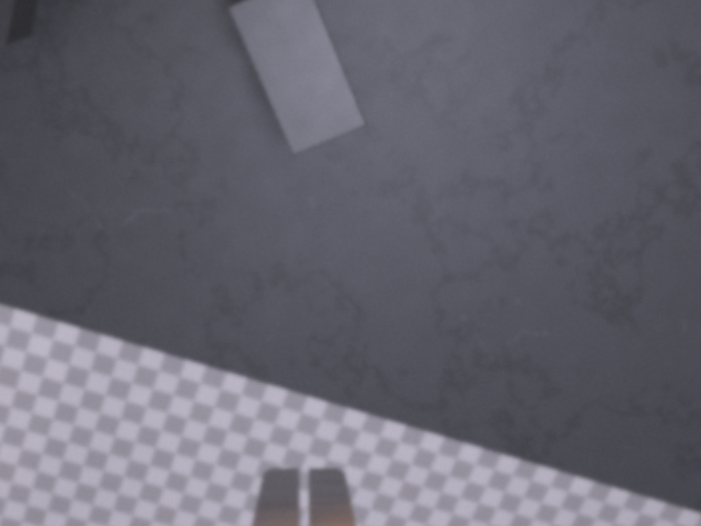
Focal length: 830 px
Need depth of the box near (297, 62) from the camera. 35 cm
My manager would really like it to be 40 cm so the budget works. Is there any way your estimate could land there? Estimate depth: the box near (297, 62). 35 cm
